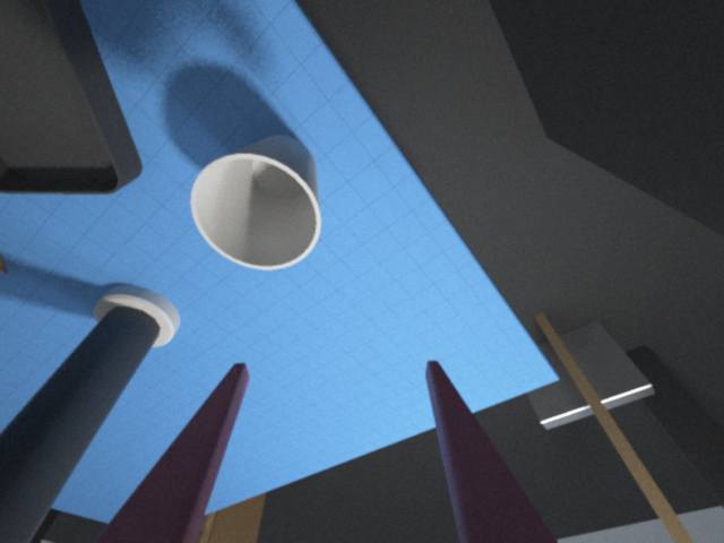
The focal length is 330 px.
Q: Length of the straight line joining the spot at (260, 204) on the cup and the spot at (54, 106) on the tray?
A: Approximately 180 mm.
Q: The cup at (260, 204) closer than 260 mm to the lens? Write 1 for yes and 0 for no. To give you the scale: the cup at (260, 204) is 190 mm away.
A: 1
